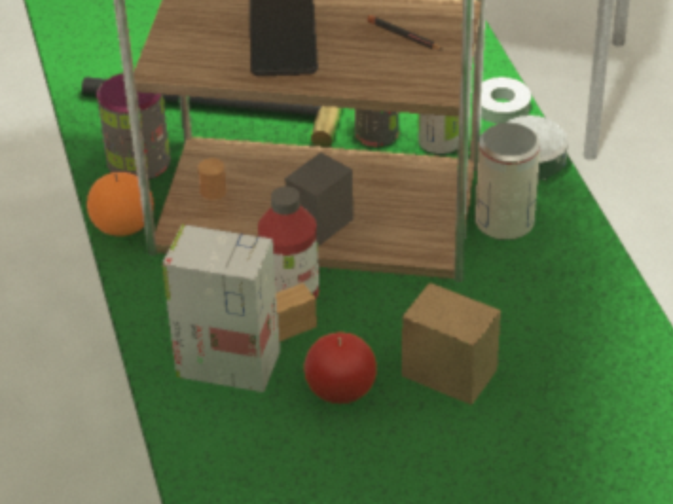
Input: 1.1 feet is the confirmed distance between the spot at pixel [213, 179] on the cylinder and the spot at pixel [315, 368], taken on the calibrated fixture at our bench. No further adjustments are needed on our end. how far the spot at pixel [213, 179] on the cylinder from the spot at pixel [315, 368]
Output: 1.1 feet
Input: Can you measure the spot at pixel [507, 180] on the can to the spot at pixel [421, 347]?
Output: approx. 0.8 feet
